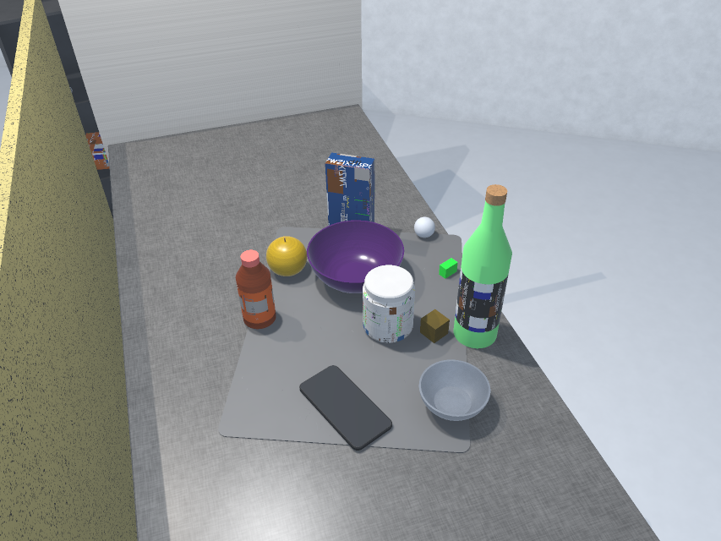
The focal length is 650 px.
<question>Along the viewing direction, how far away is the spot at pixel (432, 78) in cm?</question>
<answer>343.8 centimeters</answer>
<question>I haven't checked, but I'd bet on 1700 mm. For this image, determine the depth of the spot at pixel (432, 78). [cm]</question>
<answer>343.8 centimeters</answer>
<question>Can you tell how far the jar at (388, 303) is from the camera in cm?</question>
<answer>106.6 centimeters</answer>
